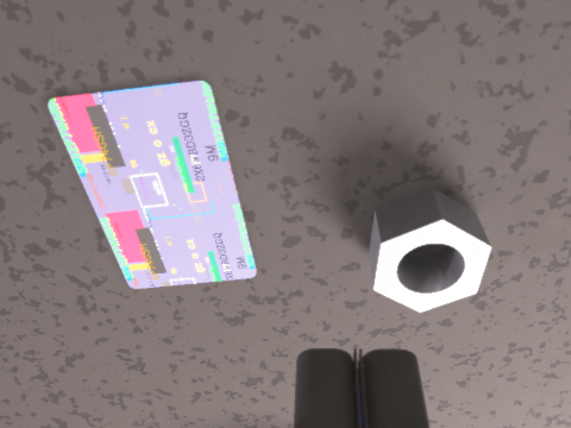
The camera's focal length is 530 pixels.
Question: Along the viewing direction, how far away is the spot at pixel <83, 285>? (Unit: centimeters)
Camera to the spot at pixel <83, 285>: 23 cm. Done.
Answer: 23 cm

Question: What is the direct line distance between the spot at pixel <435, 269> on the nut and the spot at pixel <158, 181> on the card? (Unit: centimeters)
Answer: 11.1 cm

